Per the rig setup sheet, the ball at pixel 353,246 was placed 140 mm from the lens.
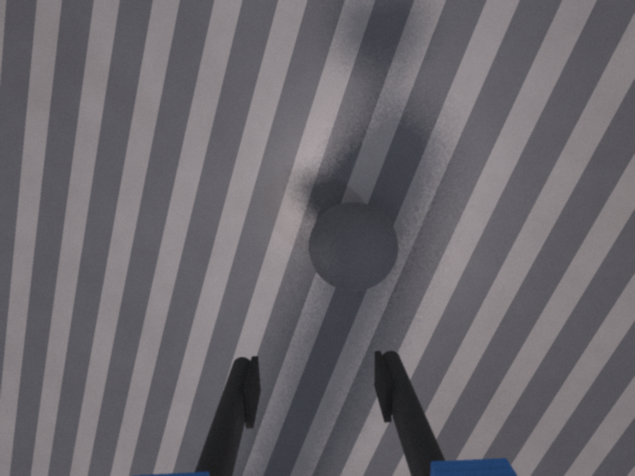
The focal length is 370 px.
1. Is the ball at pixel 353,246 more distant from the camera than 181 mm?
no
